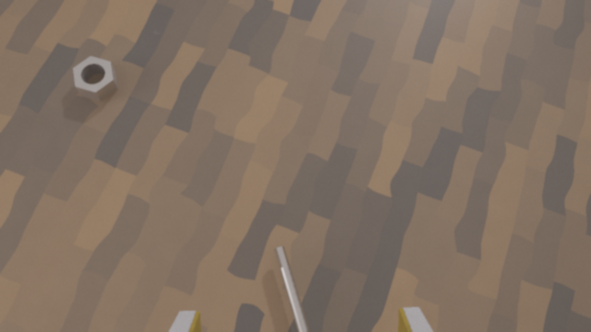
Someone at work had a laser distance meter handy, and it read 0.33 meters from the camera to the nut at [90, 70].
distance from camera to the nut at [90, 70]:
0.33 meters.
